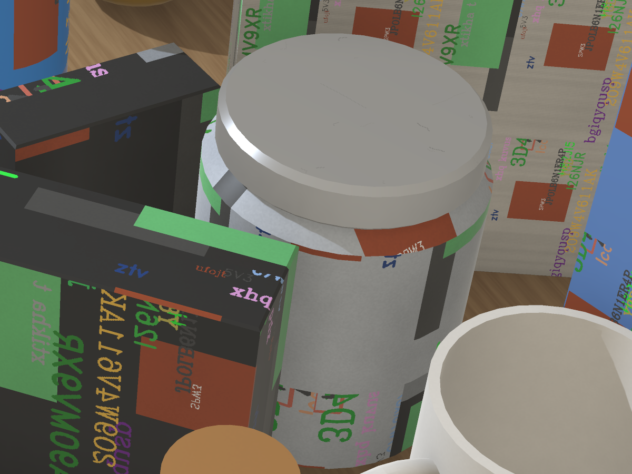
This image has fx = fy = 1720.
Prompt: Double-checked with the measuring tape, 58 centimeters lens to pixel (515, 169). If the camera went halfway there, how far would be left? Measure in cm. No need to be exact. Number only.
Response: 29

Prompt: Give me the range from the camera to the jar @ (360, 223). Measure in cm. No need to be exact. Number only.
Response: 46

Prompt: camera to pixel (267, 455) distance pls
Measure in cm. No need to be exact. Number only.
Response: 37

